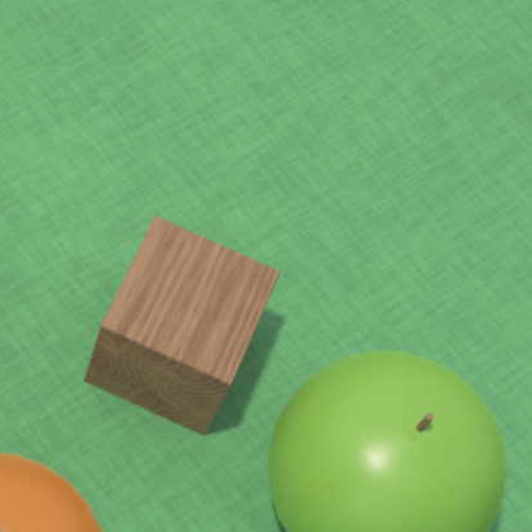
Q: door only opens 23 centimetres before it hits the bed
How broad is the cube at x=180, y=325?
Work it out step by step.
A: Distance from the camera ≈ 53.3 cm
Opposite edges: (115, 296), (244, 354)
Apparent size = sqrt((244 - 115)^2 + (354 - 296)^2) = 141 px
Focal length ≈ 1580 px
True size = distance from the camera * apparent size / focal length = 53.3 * 141 / 1580 = 4.8 cm
